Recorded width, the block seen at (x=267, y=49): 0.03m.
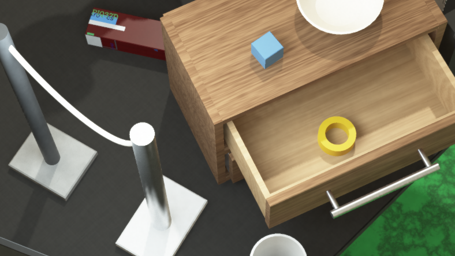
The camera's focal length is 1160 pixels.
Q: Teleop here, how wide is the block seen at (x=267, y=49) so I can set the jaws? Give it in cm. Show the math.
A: Real size = 3.0 cm (your figure)
There's nothing to calculate: the width is 3.0 cm.
